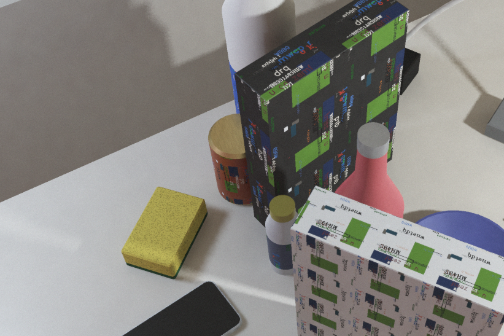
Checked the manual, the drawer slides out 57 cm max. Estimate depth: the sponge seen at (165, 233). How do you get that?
Actual span: about 7.6 cm
Opposite edges: (139, 218), (191, 245)
Span in pixels = sqrt((191 - 139)^2 + (245 - 218)^2) = 59 px
Focal length: about 750 px
Distance = focal length * actual span / span in pixels = 750 * 7.6 / 59 = 96.6 cm
